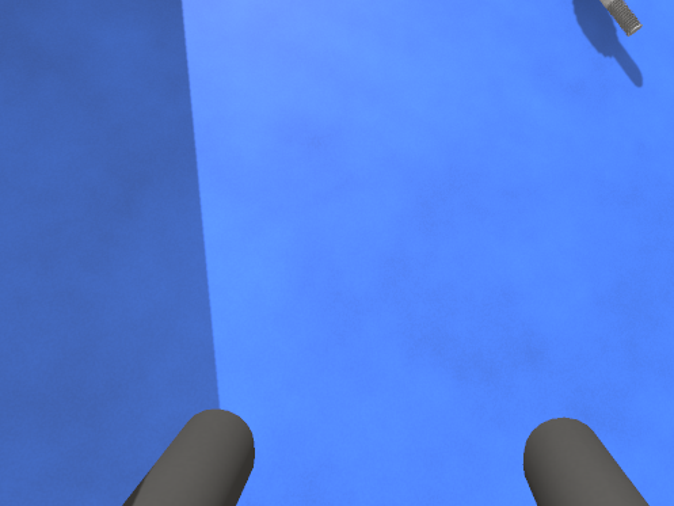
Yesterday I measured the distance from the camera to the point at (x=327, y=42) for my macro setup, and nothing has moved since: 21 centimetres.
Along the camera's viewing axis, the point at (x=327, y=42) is 21 centimetres out.
